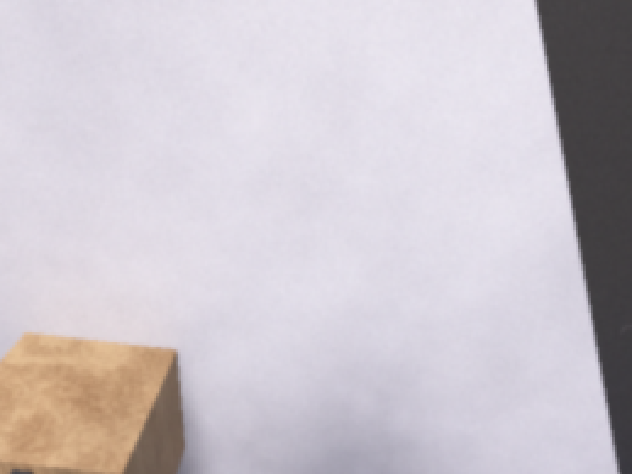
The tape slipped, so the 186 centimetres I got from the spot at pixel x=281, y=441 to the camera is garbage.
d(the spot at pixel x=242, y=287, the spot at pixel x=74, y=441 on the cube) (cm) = 6
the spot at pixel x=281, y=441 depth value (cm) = 17
